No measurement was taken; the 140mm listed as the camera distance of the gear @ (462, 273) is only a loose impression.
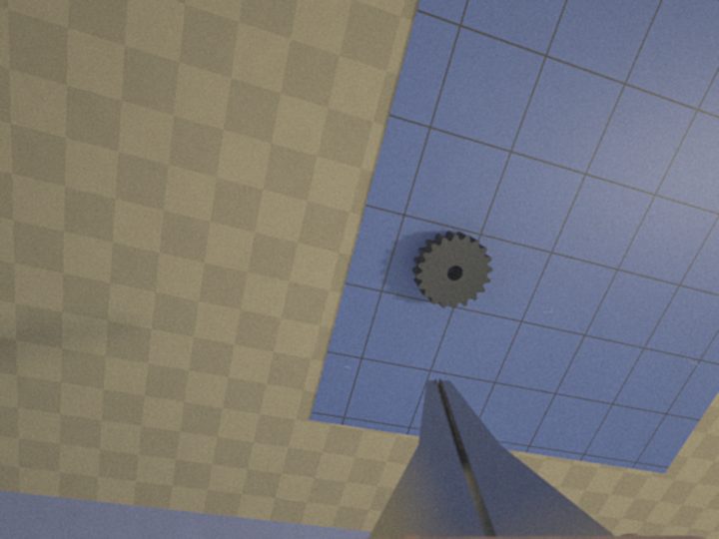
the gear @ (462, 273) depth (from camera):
173mm.
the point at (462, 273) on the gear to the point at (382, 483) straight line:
160mm.
